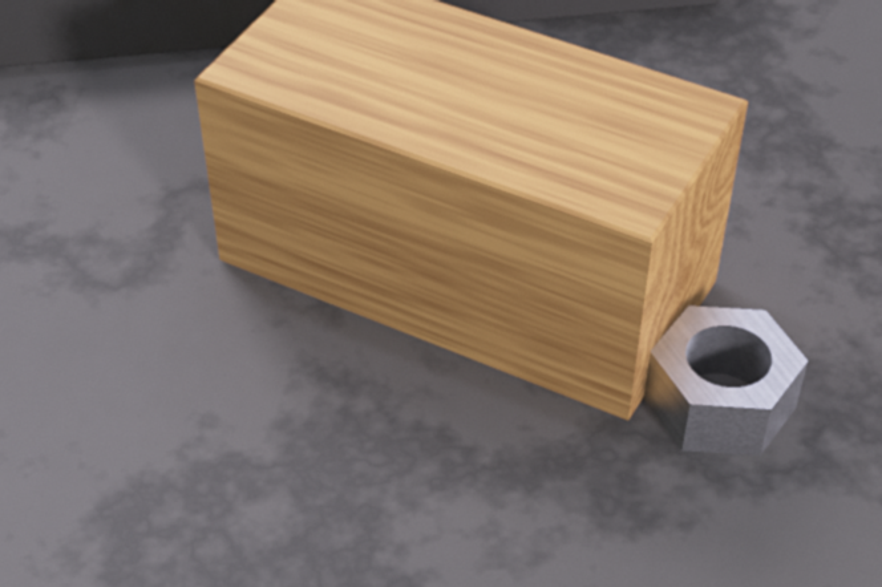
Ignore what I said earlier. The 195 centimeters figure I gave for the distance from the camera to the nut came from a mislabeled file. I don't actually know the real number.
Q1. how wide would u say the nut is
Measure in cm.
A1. 3

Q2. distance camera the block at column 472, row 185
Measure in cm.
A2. 29

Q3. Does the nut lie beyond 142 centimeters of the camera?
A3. no

